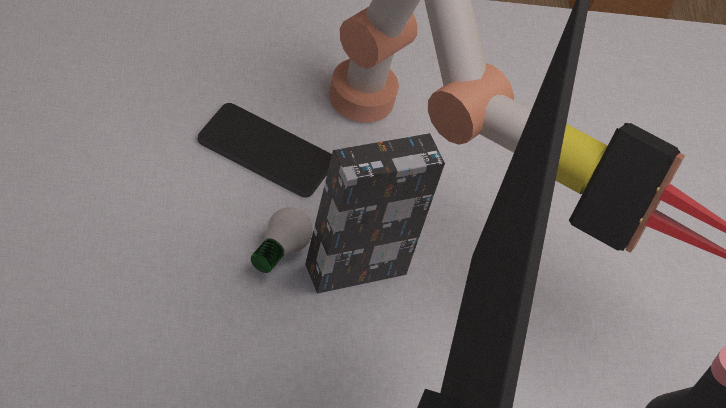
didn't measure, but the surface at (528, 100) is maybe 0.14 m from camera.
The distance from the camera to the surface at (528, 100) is 1.61 m.
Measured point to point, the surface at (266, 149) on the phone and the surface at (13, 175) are 0.27 m apart.
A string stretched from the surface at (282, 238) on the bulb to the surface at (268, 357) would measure 0.13 m.
